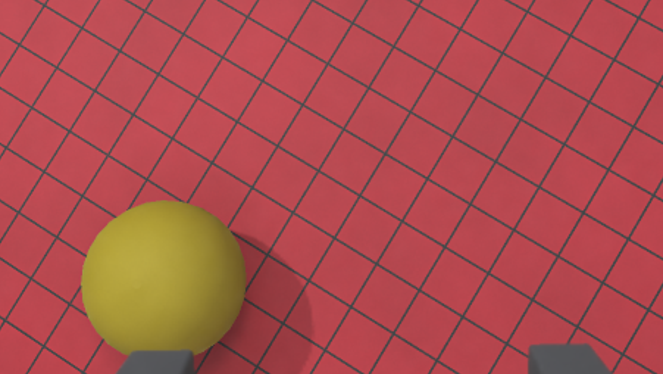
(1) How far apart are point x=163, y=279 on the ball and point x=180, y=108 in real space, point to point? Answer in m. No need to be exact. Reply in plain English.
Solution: Somewhere around 0.1 m.
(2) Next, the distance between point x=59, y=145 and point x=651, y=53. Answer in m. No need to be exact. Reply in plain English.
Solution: It's about 0.28 m.
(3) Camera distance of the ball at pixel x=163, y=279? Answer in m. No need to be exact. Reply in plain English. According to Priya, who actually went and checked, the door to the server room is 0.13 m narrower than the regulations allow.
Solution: 0.31 m, roughly.
